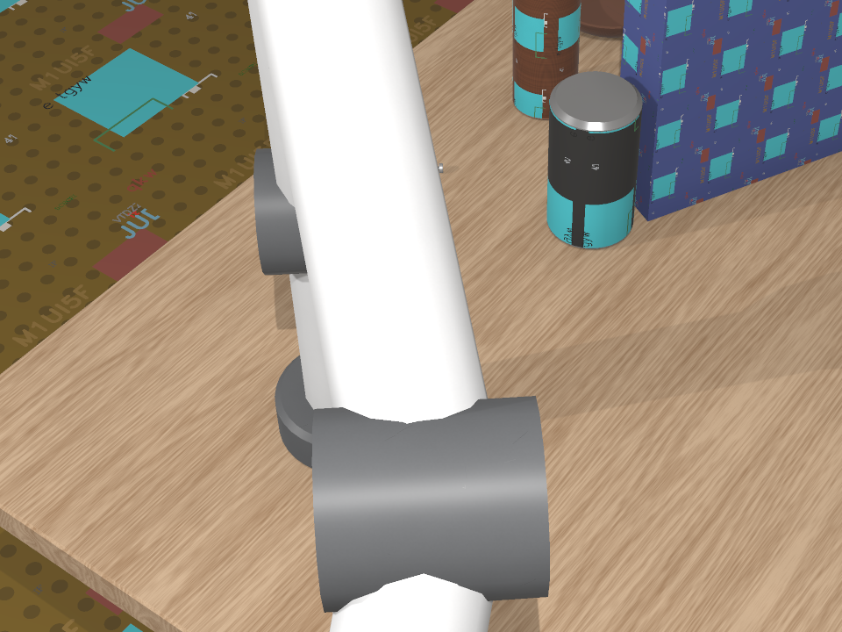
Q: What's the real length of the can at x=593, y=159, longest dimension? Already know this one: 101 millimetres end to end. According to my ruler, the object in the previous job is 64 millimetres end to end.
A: 101 millimetres
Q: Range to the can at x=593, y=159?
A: about 882 millimetres
